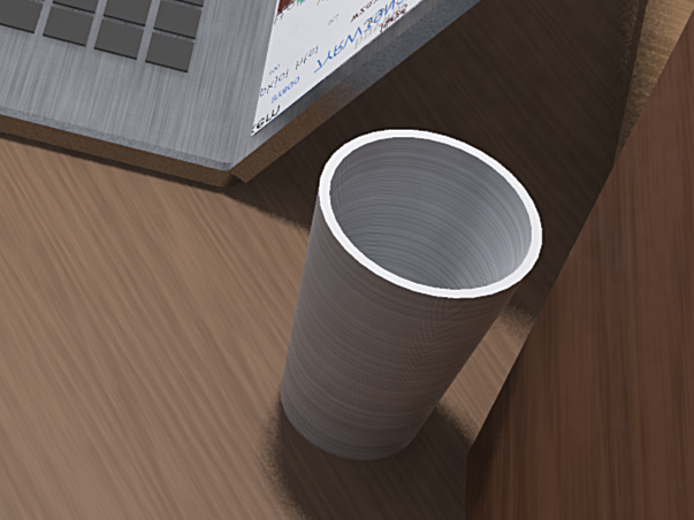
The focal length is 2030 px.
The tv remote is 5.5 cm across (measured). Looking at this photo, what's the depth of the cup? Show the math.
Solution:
True span ≈ 6.0 cm
Opposite edges: (309, 237), (473, 350)
Span in pixels = √((473 − 309)² + (350 − 237)²) = 199 px
Depth = focal length × true span / span in pixels = 2030 × 6.0 / 199 = 61.2 cm
